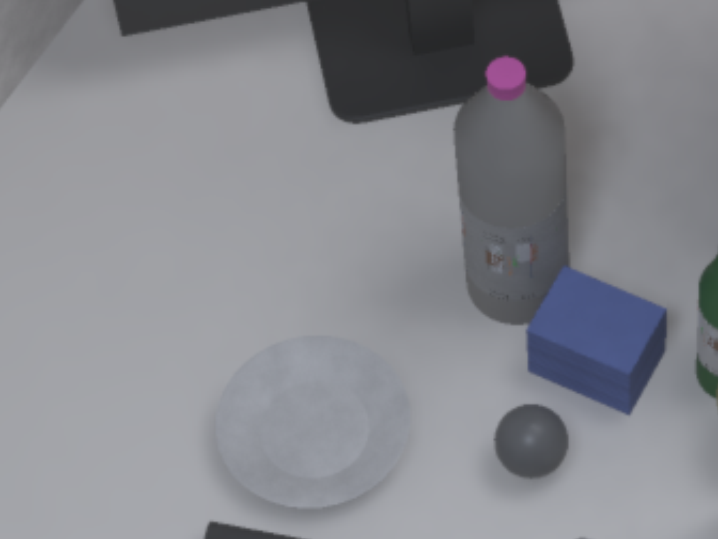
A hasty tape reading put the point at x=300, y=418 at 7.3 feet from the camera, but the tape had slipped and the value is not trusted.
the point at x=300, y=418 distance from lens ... 8.7 feet
